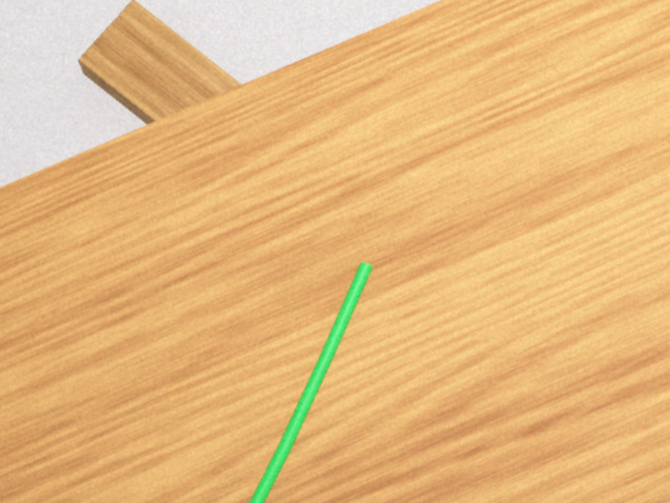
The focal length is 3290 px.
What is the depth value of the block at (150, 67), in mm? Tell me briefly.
1078 mm.
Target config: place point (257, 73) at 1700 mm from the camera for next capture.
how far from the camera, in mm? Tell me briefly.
1091 mm from the camera.
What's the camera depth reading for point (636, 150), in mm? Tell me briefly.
Maybe 970 mm.
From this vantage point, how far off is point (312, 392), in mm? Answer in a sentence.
Point (312, 392) sits about 951 mm away.
